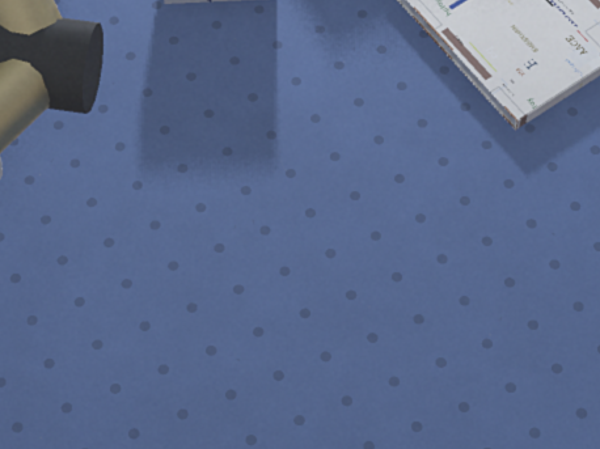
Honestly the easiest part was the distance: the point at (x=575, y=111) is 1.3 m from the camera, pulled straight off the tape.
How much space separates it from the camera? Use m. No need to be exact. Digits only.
1.3
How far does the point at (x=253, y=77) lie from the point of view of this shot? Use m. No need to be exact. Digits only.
1.3
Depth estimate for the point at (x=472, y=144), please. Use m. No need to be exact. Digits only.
1.3
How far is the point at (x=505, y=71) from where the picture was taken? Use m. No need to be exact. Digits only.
1.3
